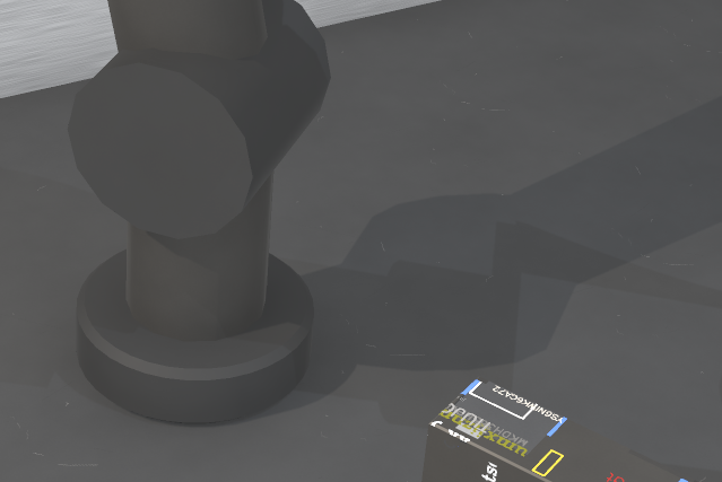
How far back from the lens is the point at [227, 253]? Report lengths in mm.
roughly 927 millimetres
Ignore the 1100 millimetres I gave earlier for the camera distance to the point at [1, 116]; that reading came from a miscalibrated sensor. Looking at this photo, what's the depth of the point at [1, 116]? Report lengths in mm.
roughly 1174 millimetres
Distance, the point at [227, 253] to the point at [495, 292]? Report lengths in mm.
roughly 196 millimetres
